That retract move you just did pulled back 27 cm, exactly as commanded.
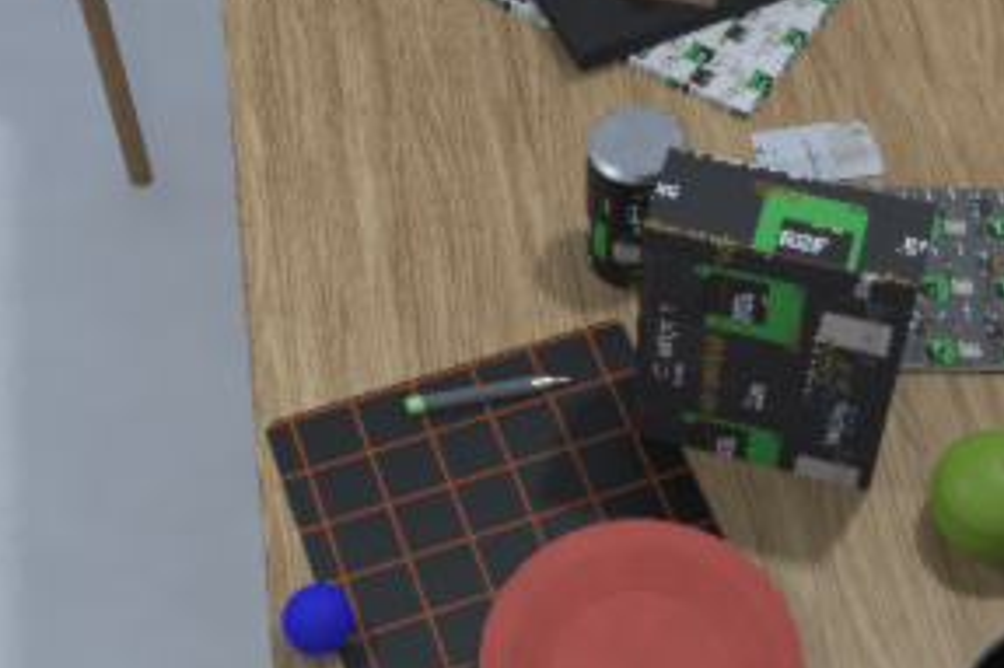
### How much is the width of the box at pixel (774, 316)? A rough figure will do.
about 15 cm

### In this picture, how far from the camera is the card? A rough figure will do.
about 141 cm

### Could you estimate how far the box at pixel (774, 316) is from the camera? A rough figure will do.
about 112 cm

